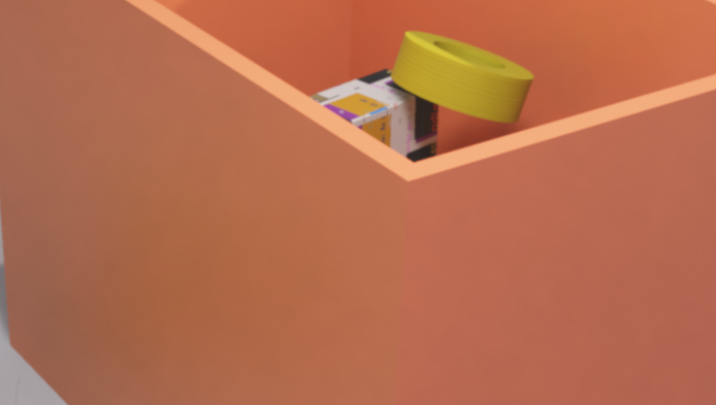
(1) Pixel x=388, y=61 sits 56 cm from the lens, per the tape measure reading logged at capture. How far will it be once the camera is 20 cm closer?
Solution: 36 cm
